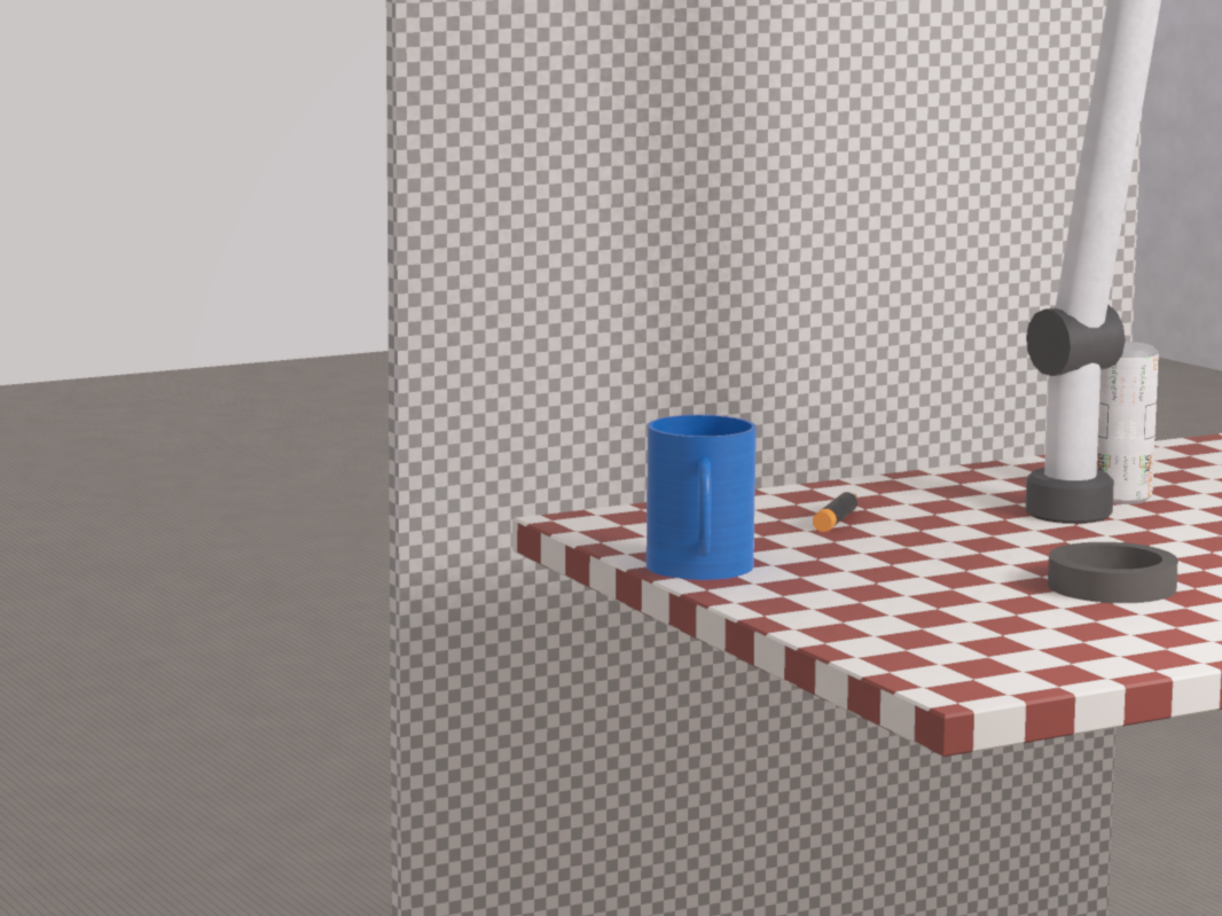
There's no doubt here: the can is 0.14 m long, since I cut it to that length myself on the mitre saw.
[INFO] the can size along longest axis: 0.14 m
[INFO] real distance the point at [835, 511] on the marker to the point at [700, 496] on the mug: 0.24 m
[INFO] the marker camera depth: 2.78 m
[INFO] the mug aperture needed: 0.08 m
